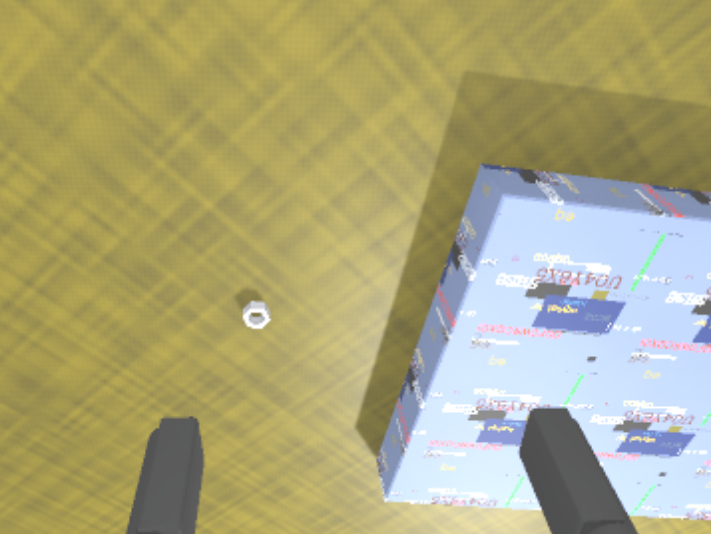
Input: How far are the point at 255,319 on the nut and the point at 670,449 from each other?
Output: 8 inches
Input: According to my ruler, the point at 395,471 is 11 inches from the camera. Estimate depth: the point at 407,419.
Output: 11 inches
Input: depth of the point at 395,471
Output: 11 inches
